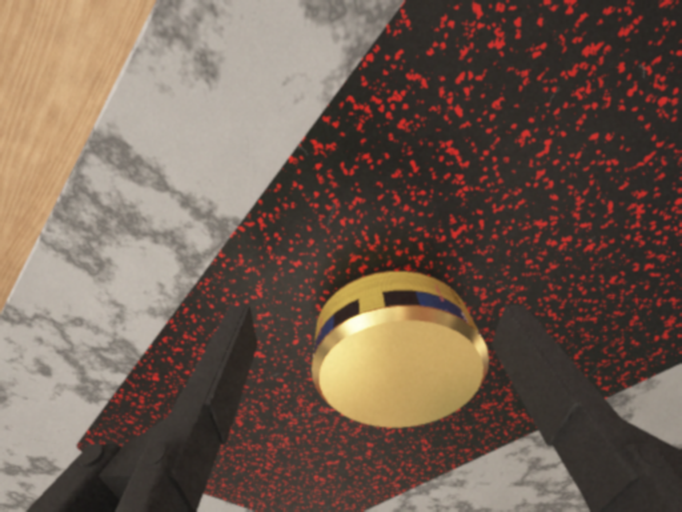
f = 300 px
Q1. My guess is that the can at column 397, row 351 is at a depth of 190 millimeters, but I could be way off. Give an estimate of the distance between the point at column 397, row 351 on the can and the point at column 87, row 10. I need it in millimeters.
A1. Straight line: 1054 millimeters.

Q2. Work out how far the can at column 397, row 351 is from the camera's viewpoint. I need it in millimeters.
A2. I'd estimate 132 millimeters.

